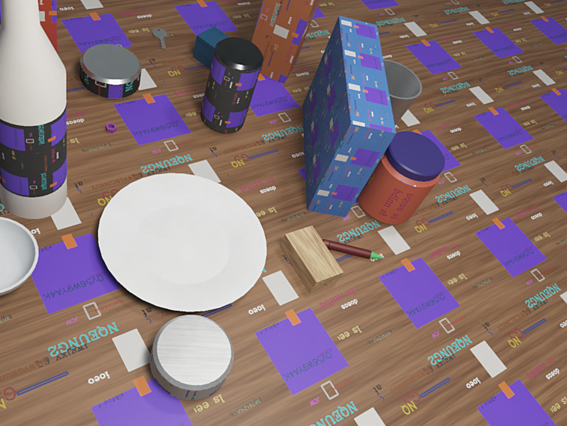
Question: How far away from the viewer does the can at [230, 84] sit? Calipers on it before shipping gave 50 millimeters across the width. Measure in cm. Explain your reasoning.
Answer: True size ≈ 5.0 cm (as stated)
Opposite edges: (208, 80), (253, 90)
Size in pixels = √((253 - 208)² + (90 - 80)²) = 46 px
Focal length ≈ 590 px
Depth = focal length × true size / size in pixels = 590 × 5.0 / 46 = 64.1 cm
